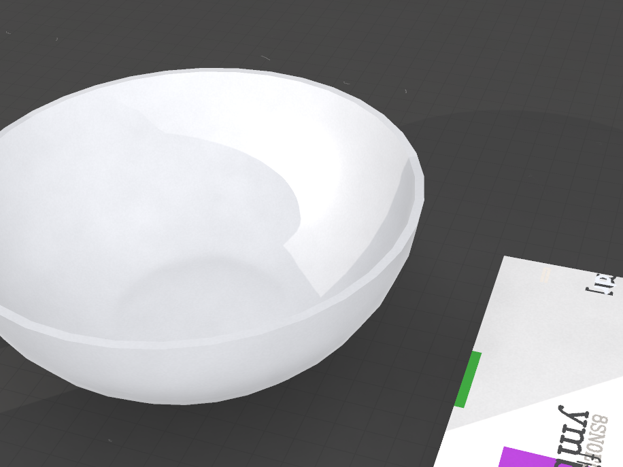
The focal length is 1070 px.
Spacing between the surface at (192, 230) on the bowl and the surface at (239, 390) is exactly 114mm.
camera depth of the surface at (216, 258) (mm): 410
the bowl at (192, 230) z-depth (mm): 419
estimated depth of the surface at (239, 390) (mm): 319
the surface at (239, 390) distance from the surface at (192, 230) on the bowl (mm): 114
